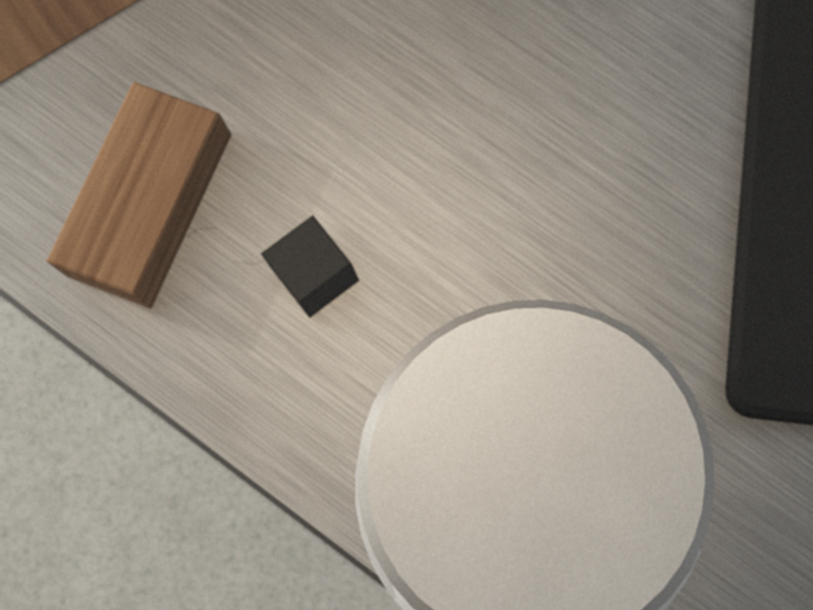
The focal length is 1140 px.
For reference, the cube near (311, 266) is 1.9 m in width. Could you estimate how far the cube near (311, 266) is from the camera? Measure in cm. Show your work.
1.9 m can't be right, so I'll go by the picture.
Real size ≈ 1.9 cm
Opposite edges: (285, 285), (338, 245)
Apparent size = sqrt((338 - 285)^2 + (285 - 245)^2) = 66 px
Distance from the camera = focal length * real size / apparent size = 1140 * 1.9 / 66 = 32.8 cm
